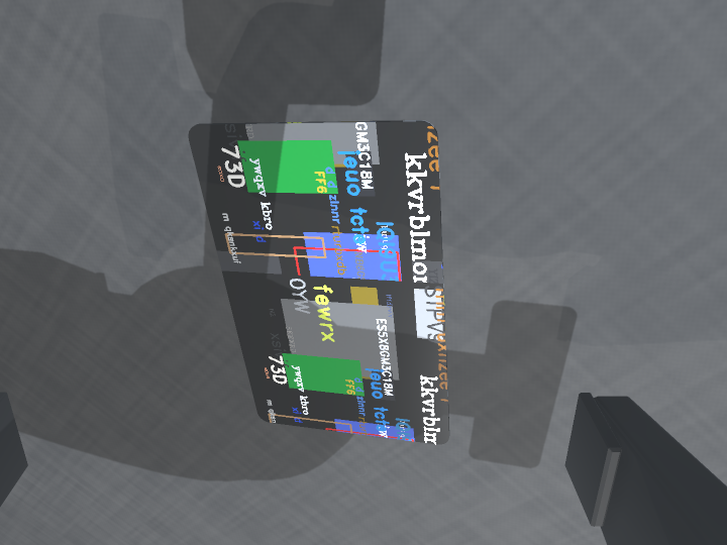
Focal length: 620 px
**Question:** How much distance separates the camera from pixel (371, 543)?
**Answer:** approximately 19.3 centimetres

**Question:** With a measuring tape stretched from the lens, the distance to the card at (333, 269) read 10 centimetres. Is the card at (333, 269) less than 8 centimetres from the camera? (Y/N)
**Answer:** N

